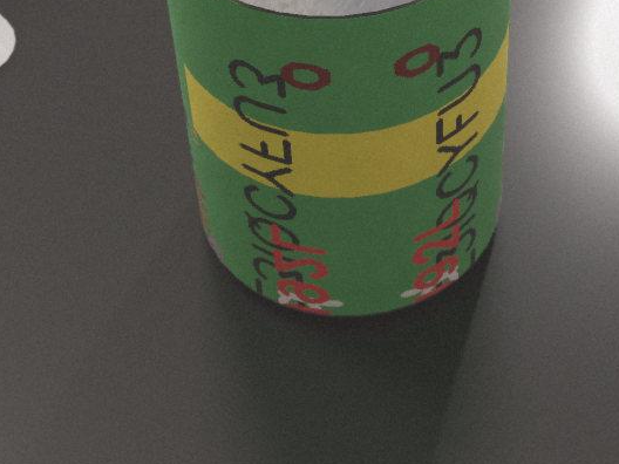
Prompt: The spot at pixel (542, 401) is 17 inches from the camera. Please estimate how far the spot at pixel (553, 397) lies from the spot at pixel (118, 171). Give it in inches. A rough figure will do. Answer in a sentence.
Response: A string stretched from the spot at pixel (553, 397) to the spot at pixel (118, 171) would measure 5 inches.

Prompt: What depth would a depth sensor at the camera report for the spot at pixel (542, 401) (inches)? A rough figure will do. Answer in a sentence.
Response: The distance between the lens and the spot at pixel (542, 401) is 17 inches.

